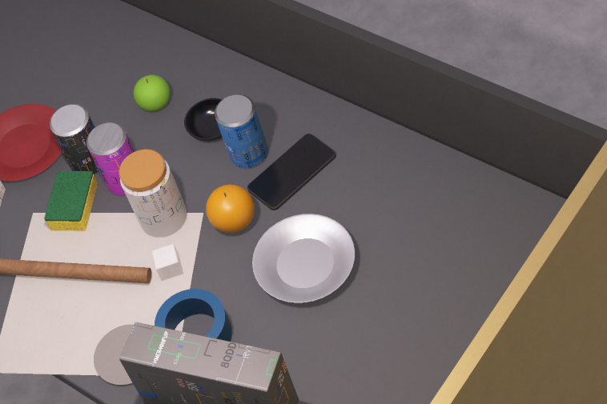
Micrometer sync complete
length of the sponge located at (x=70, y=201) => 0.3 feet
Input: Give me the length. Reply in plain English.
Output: The longest visible dimension of the sponge located at (x=70, y=201) is 0.3 feet.
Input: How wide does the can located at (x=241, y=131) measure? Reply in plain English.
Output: The can located at (x=241, y=131) measures 0.2 feet across.
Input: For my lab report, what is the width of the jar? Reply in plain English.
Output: The physical width of the jar comes out to 0.2 feet.
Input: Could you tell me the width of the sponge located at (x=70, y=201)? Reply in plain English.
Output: Edge to edge, the sponge located at (x=70, y=201) spans 0.2 feet.
